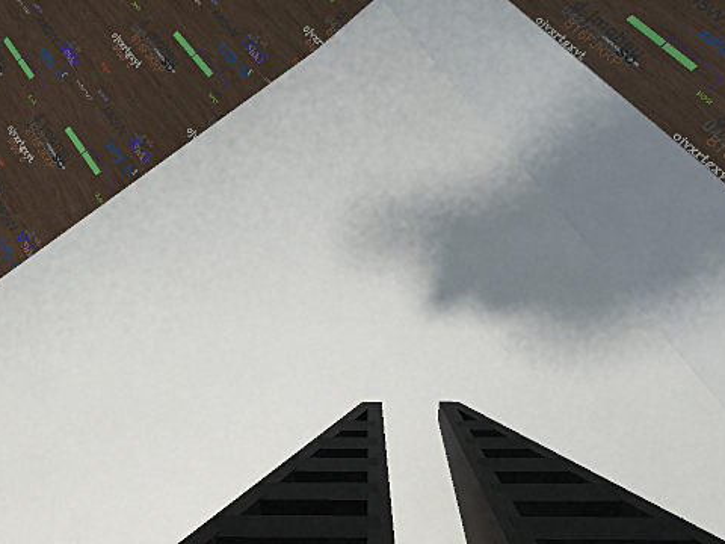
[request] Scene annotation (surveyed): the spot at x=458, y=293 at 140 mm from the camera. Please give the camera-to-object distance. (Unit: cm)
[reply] 14
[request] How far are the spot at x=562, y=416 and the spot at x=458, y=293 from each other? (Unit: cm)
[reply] 5.1
